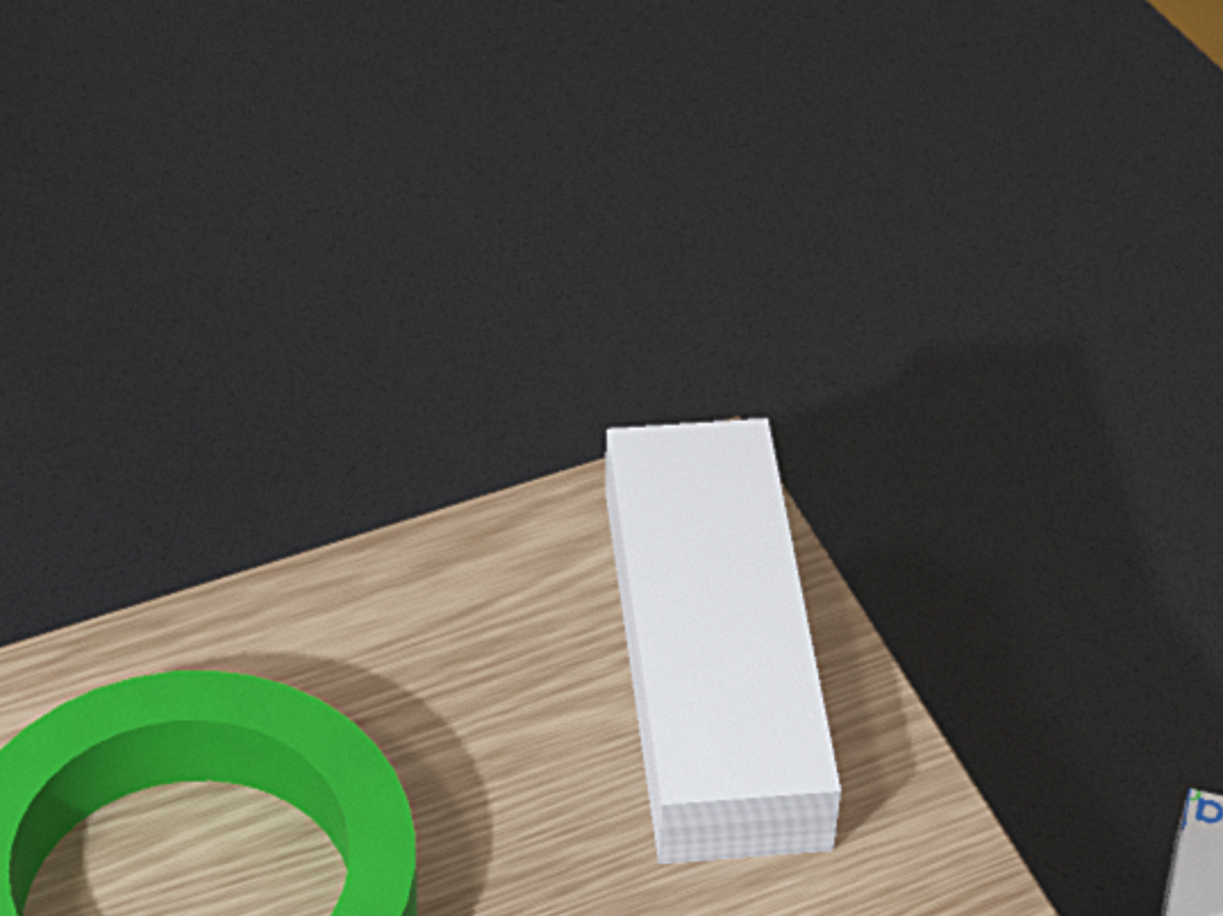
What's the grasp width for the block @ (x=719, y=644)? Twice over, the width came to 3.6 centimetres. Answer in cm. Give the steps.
Physical span ≈ 3.6 cm, as given
So the width is 3.6 cm.
